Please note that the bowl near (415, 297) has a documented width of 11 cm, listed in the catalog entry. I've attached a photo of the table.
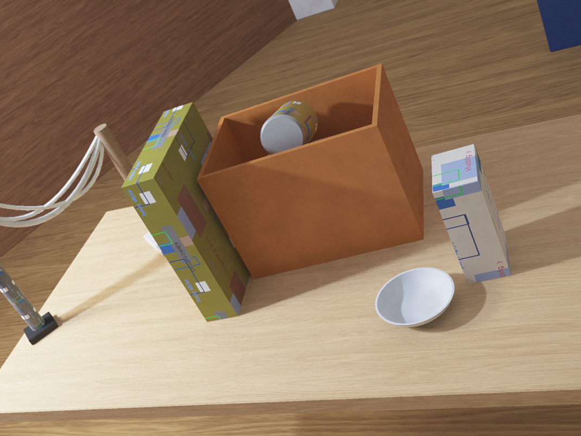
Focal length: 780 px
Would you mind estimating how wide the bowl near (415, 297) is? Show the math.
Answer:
Actual span ≈ 11.0 cm (from the question)
So the width is 11.0 cm.
